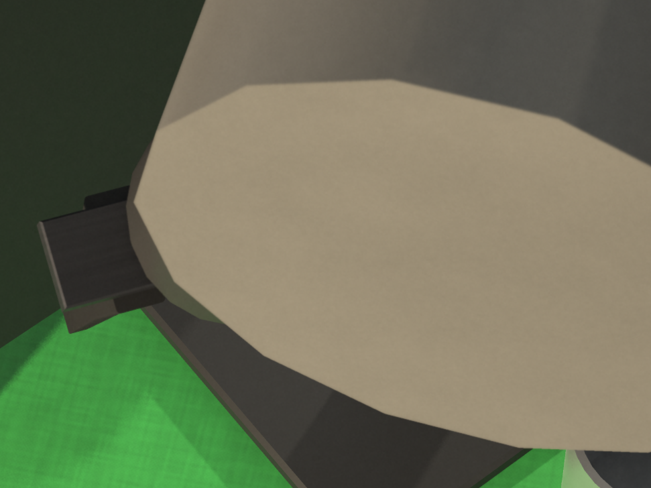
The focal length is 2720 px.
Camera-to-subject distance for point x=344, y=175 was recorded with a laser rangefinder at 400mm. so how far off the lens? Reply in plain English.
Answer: In camera coordinates, point x=344, y=175 has a depth of 400mm.
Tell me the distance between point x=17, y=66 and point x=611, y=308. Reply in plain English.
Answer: Measured point to point, point x=17, y=66 and point x=611, y=308 are 372mm apart.
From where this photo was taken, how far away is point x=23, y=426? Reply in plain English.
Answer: Seen from the camera, point x=23, y=426 lies at a depth of 1019mm.
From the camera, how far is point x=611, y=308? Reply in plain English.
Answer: Point x=611, y=308 has a depth from the camera of 411mm.
